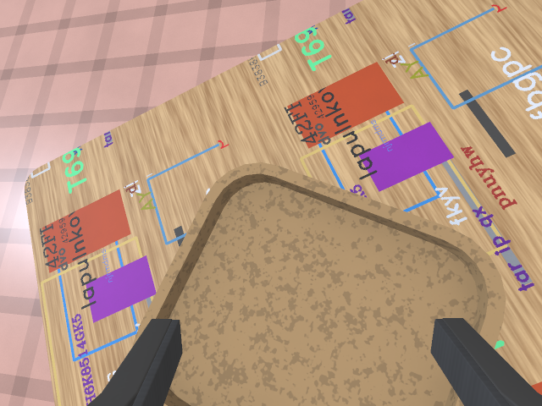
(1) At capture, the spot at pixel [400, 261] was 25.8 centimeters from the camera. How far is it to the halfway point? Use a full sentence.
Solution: That comes to 12.9 centimeters.
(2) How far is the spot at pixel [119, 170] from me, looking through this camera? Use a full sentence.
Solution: The distance between the lens and the spot at pixel [119, 170] is 34.5 centimeters.
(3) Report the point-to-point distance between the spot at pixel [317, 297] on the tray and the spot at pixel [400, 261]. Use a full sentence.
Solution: From the spot at pixel [317, 297] on the tray to the spot at pixel [400, 261] it is 6.6 centimeters.
